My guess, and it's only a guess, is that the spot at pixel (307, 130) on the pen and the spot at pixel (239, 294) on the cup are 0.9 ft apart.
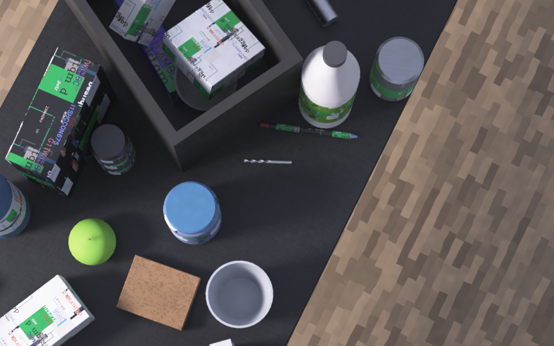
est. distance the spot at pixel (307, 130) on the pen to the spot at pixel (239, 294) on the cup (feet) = 0.8
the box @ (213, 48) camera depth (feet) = 6.3
